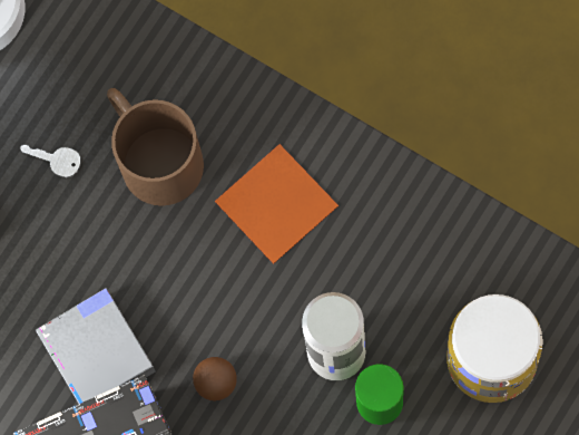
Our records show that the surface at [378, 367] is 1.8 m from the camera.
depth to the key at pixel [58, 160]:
1.92 m
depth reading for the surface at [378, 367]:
1.8 m
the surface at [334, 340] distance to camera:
1.75 m
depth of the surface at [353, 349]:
1.77 m
